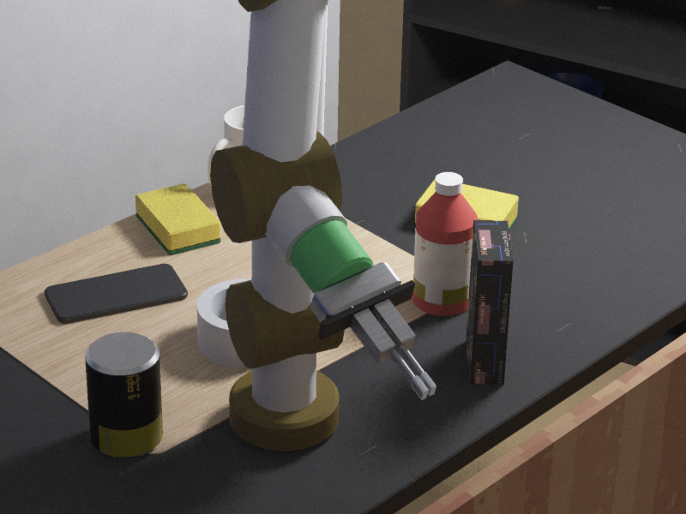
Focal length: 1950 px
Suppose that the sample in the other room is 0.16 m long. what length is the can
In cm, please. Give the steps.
Depth ≈ 196.0 cm
Endpoints: (121, 332), (126, 457)
Span in pixels = sqrt((126 - 121)^2 + (457 - 332)^2) = 125 px
Physical span = depth * span in pixels / focal length = 196.0 * 125 / 1950 = 12.6 cm
